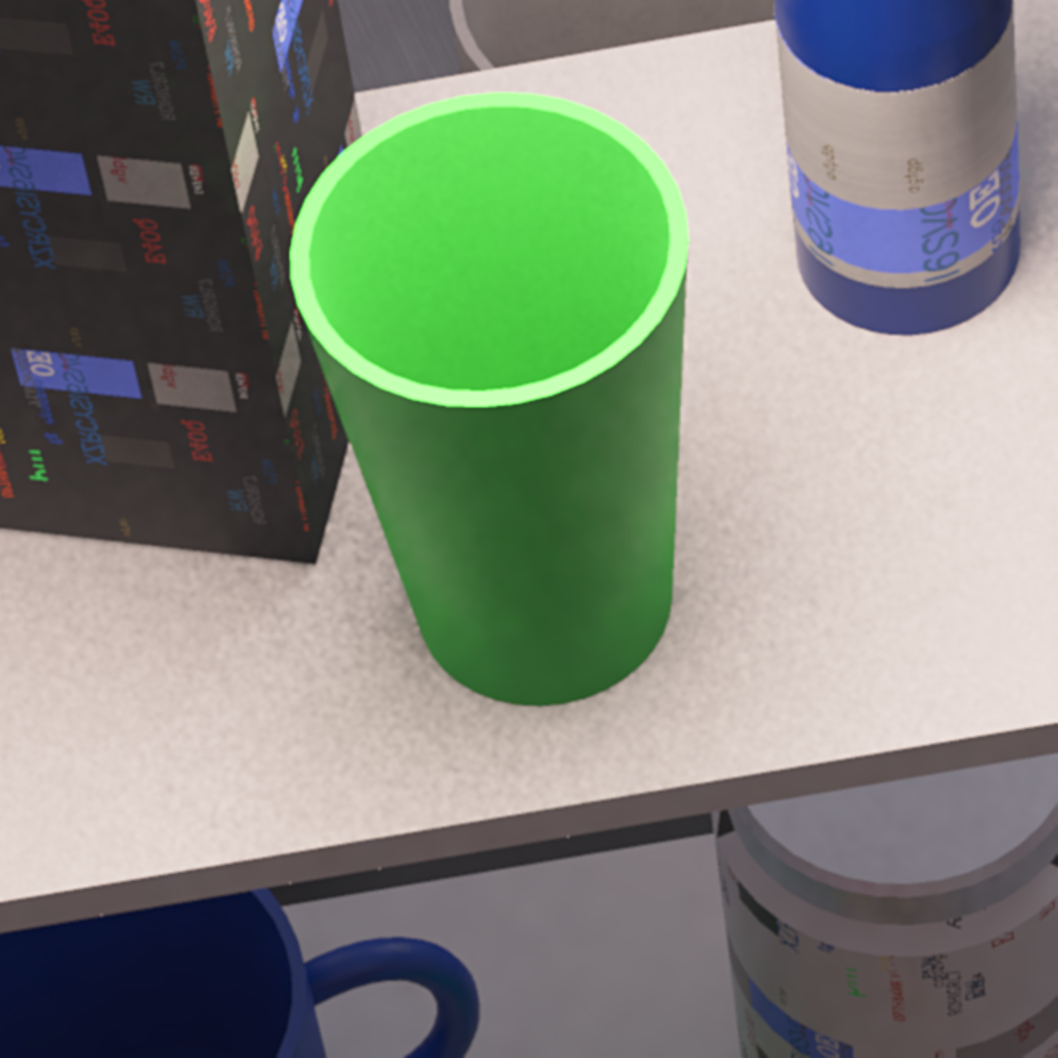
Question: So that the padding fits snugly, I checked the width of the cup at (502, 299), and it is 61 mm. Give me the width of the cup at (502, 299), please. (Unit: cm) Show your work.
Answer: Real span ≈ 6.1 cm, as given
So the width is 6.1 cm.
